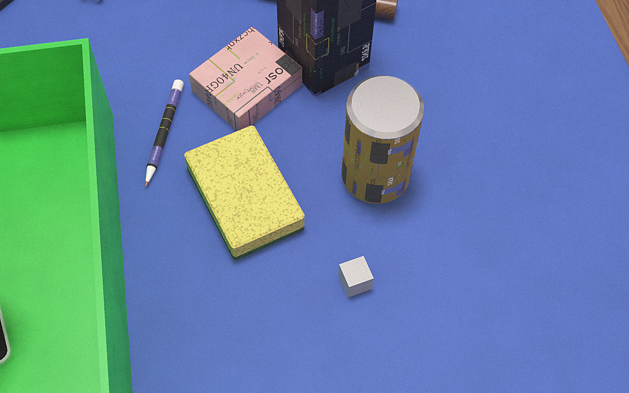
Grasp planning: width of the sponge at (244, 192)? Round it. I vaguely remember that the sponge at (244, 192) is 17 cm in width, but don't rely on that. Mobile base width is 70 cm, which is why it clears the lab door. 8 cm
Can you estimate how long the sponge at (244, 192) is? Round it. 12 cm
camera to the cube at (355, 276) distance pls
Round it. 80 cm
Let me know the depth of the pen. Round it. 89 cm
